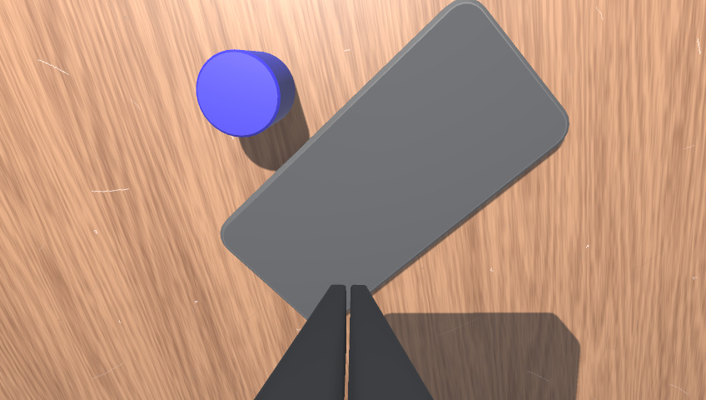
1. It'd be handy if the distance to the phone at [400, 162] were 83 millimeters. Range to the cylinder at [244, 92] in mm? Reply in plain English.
The range from the camera to the cylinder at [244, 92] is 134 millimeters.
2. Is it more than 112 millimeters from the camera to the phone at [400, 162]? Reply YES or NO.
YES
